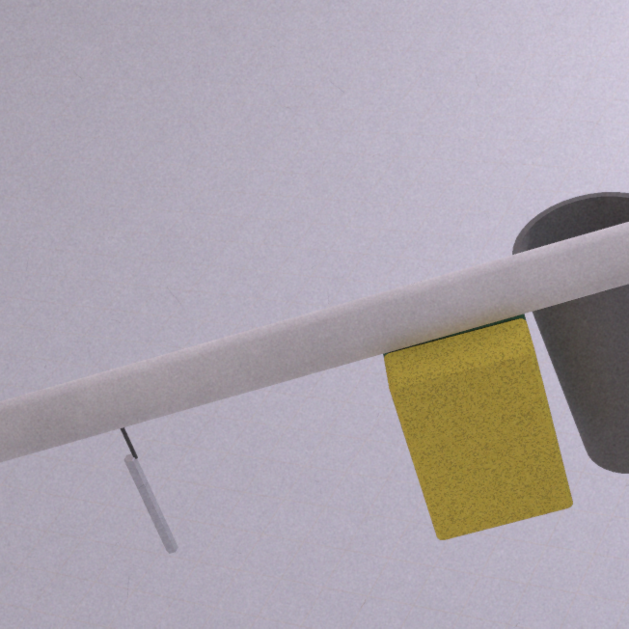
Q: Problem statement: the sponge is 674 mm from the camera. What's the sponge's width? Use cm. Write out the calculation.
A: Distance from the camera = 67.4 cm (your figure)
Edges: (409, 449), (549, 409)
Span in the image = sqrt((549 - 409)**2 + (449 - 409)**2) = 146 px
Focal length ~ 1740 px
Real span = distance from the camera * span in the image / focal length = 67.4 * 146 / 1740 = 5.7 cm
